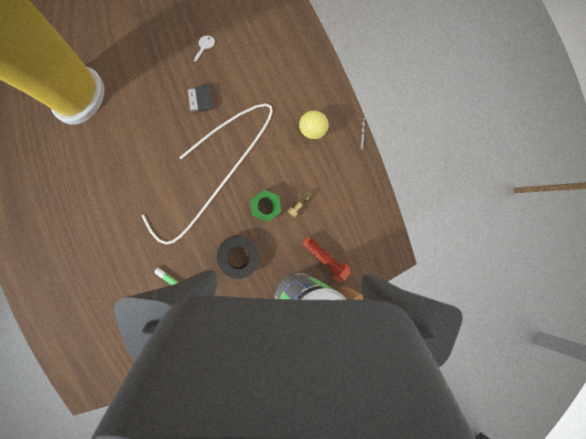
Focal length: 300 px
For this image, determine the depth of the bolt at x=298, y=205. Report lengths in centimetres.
43.5 centimetres.
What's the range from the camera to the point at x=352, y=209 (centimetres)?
46.9 centimetres.
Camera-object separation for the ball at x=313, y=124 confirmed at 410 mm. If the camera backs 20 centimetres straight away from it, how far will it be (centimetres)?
61 centimetres.
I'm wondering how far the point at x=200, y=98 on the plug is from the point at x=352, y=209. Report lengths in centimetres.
28.7 centimetres.
